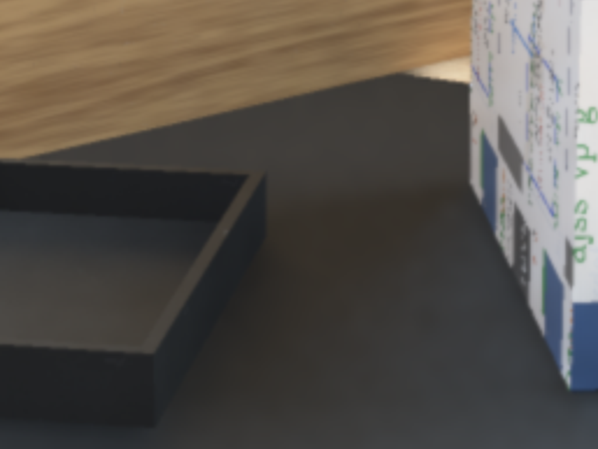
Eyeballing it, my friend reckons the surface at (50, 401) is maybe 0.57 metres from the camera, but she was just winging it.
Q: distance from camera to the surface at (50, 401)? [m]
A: 0.471 m or so.
